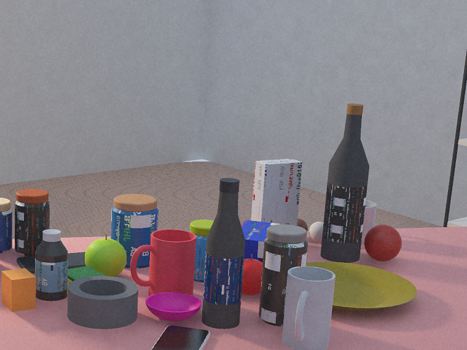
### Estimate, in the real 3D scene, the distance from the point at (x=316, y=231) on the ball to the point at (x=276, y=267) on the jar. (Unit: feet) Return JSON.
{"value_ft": 1.6}

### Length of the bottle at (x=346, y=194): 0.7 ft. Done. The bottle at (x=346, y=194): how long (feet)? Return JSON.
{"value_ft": 0.7}

